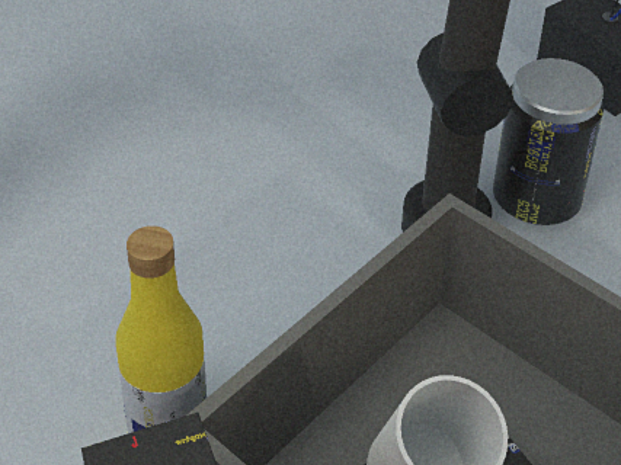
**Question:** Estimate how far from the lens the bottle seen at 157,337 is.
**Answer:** approximately 76.3 cm

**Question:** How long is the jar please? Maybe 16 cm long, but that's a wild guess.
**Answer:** approximately 15.6 cm

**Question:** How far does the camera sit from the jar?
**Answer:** approximately 100.7 cm

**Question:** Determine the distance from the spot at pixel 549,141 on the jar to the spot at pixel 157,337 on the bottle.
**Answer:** approximately 41 cm

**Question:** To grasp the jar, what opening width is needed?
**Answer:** approximately 8.2 cm

